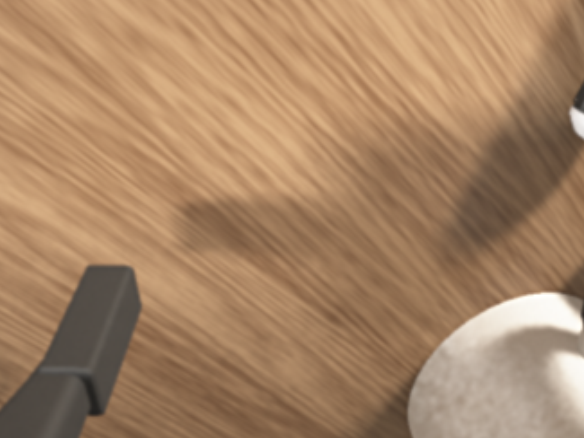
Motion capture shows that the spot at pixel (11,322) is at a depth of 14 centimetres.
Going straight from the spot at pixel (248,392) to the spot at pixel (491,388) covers 5 centimetres.
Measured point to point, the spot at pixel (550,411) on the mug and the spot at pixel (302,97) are 8 centimetres apart.
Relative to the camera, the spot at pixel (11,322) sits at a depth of 14 centimetres.
